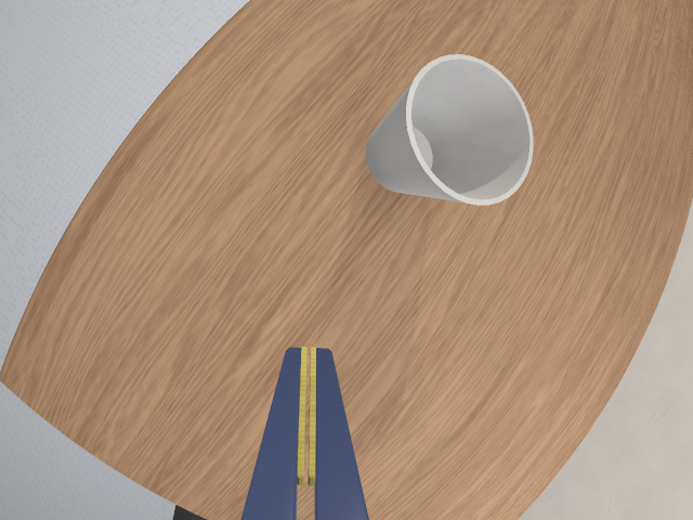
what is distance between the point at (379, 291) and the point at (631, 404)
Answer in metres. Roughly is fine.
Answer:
Looks like 0.47 m.
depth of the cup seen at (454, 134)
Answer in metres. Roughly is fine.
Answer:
About 0.25 m from the camera.
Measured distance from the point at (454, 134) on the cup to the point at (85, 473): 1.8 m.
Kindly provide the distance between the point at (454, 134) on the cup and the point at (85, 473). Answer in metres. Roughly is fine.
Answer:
It's 1.8 m.
